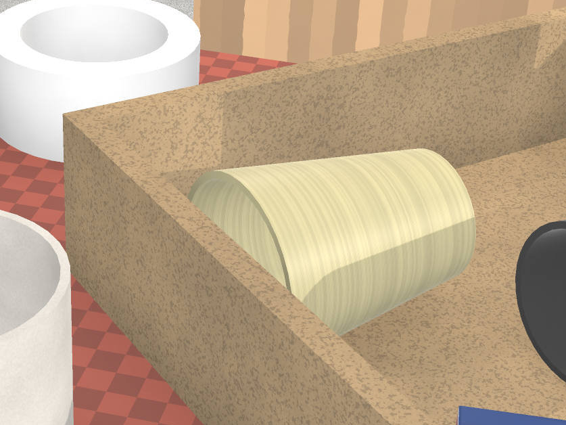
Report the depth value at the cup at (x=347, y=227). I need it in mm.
478 millimeters.

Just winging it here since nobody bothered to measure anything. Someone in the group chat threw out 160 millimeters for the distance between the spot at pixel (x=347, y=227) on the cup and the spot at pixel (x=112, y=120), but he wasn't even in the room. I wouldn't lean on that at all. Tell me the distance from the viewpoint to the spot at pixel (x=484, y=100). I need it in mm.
648 millimeters.

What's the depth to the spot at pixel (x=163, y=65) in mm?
638 millimeters.

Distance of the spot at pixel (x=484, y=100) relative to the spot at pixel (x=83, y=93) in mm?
198 millimeters.

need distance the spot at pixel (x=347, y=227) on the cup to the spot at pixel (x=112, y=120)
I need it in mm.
114 millimeters.

